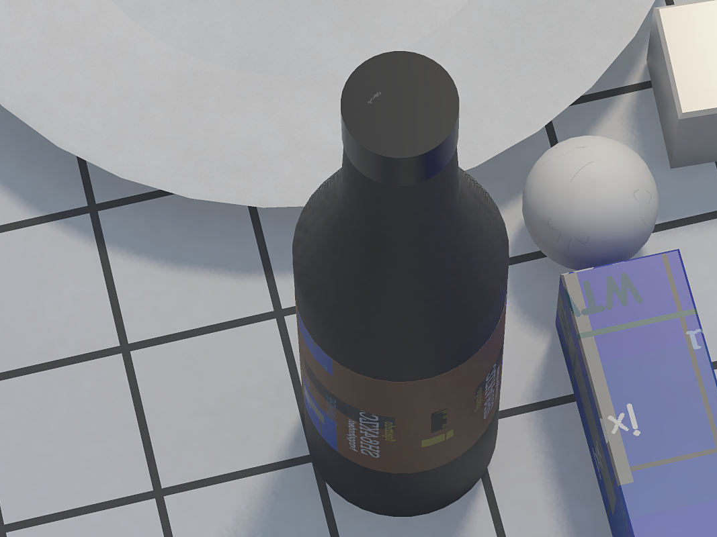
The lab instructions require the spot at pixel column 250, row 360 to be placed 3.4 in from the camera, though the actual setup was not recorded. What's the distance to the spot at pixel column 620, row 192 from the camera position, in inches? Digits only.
42.6
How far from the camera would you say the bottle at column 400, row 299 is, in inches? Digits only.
37.1
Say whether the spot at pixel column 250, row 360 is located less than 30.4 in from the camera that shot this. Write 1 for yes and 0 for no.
0
